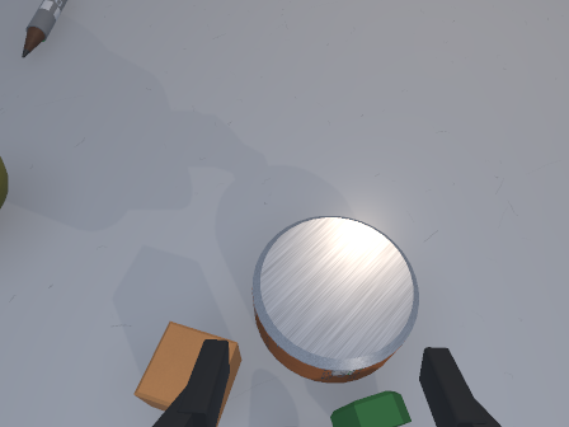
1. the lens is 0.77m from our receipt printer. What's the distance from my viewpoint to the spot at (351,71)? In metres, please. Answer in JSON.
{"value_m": 0.352}
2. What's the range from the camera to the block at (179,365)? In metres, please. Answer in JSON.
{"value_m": 0.175}
